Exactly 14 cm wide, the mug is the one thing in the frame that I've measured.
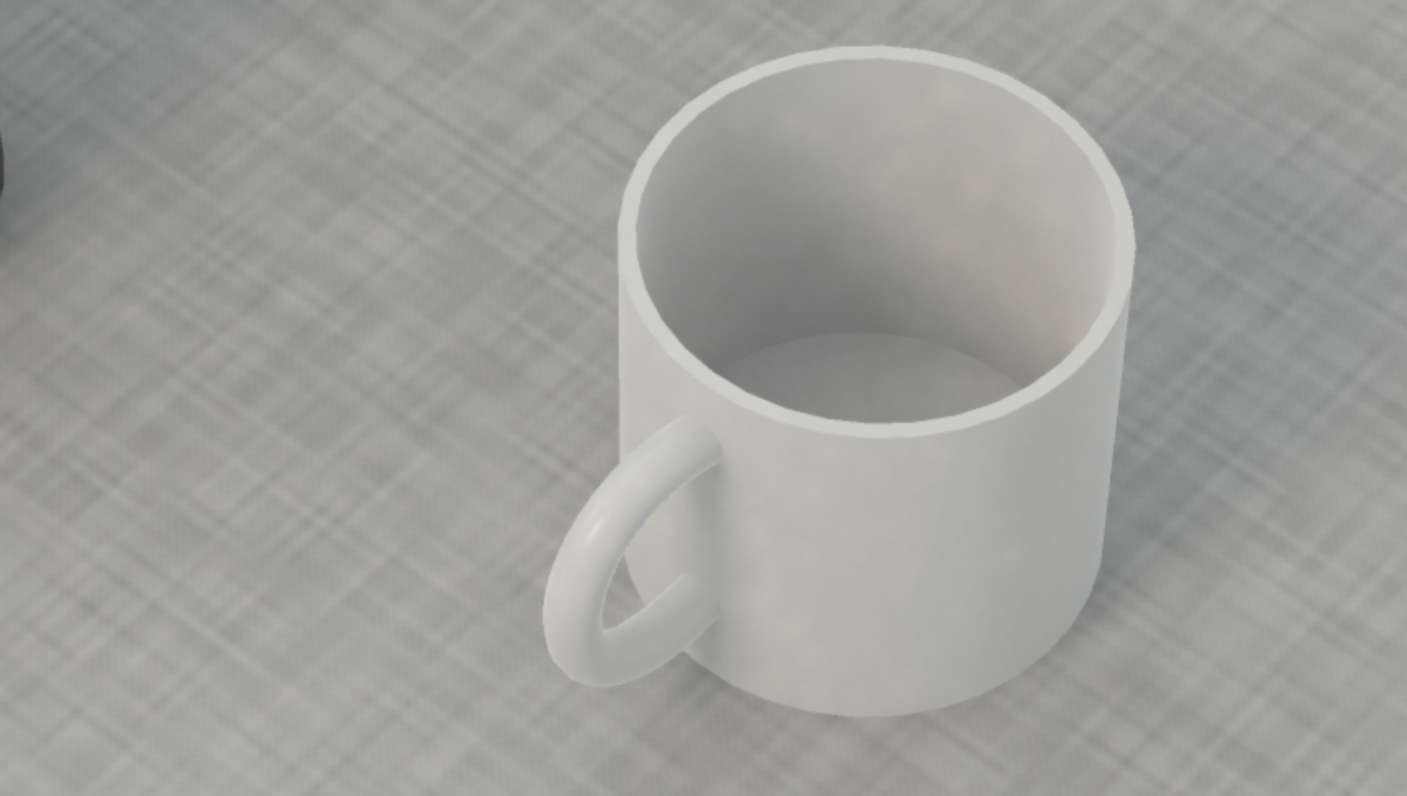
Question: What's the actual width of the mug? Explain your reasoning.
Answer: Actual size = 14.0 cm (from the question)
There's nothing to calculate: the width is 14.0 cm.
